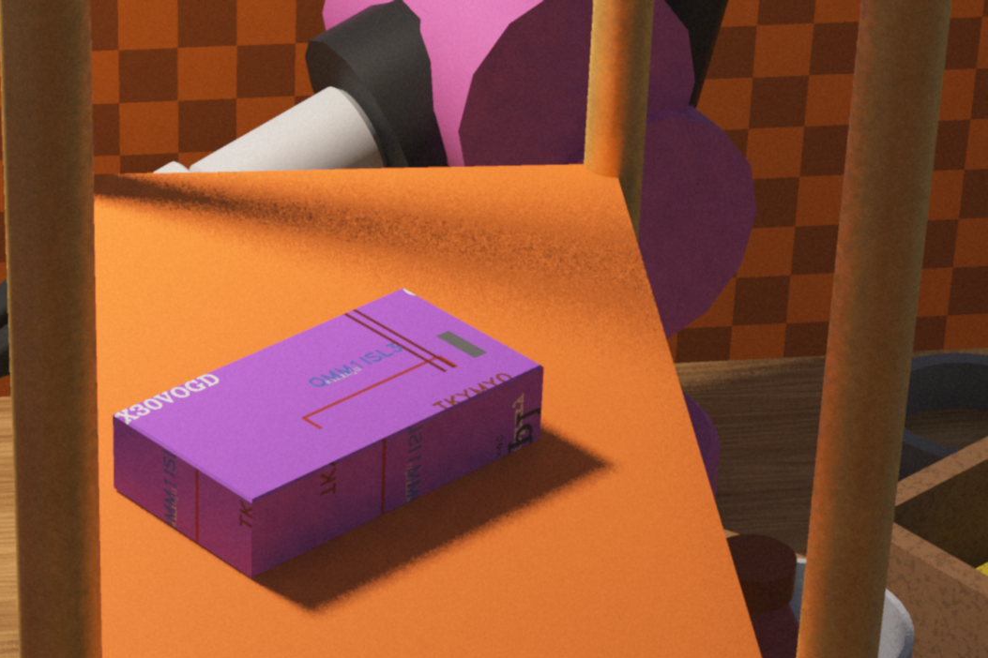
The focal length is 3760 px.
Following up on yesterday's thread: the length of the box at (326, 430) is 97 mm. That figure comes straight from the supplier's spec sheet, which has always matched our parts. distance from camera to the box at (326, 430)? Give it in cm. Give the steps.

True size ≈ 9.7 cm (as stated)
Opposite edges: (149, 510), (515, 350)
Size in pixels = √((515 − 149)² + (510 − 350)²) = 399 px
Distance from the camera = focal length × true size / size in pixels = 3760 × 9.7 / 399 = 91.4 cm
